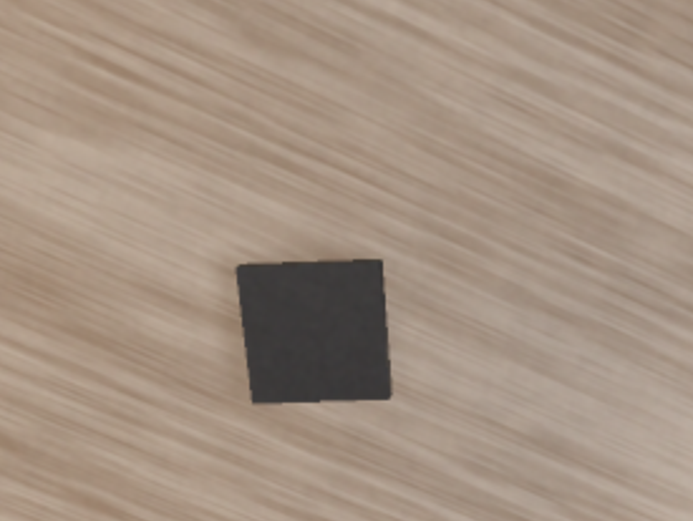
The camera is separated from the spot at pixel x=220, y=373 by 35.9 centimeters.
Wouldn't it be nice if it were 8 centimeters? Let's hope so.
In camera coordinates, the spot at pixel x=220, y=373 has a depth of 35.9 centimeters.
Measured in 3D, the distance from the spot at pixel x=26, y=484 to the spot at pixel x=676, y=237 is 26.9 centimeters.
